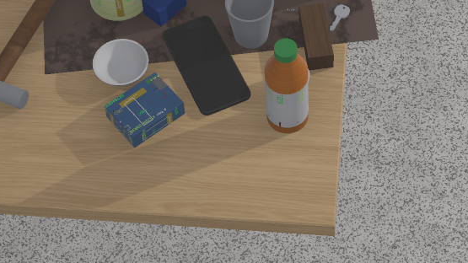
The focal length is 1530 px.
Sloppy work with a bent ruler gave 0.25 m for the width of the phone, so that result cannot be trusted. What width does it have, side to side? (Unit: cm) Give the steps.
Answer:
Depth: about 214.3 cm
Edge pixels: (182, 77), (228, 53)
Size in pixels = sqrt((228 - 182)^2 + (77 - 53)^2) = 52 px
True size = depth * size in pixels / focal length = 214.3 * 52 / 1530 = 7.3 cm
